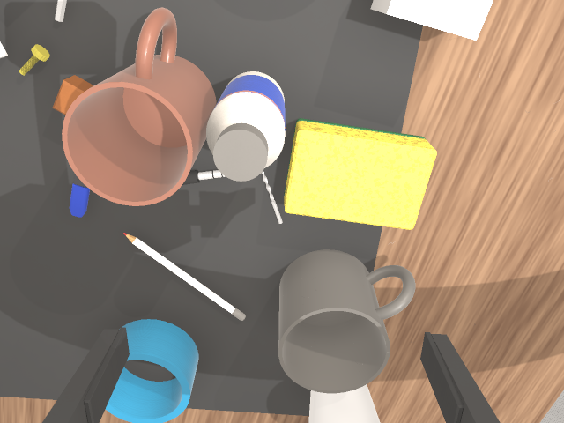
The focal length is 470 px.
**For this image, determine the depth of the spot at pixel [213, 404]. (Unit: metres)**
0.516

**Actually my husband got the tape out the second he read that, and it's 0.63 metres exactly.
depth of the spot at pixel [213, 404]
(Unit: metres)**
0.63

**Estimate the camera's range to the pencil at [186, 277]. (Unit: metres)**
0.532

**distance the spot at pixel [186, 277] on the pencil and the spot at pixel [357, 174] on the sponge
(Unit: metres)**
0.229

